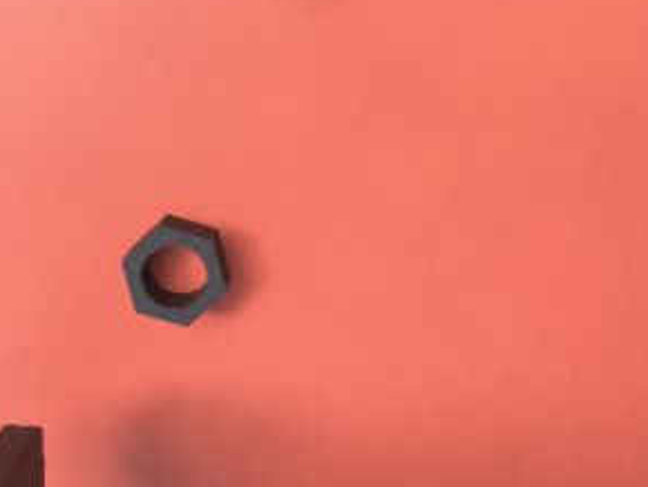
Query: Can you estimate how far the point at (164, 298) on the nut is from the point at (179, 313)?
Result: ~0.4 cm
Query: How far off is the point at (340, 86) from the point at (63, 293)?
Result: ~4.9 cm
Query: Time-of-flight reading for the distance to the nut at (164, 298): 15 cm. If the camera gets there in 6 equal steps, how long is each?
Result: 2.5 cm
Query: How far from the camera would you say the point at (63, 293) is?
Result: ~15.4 cm
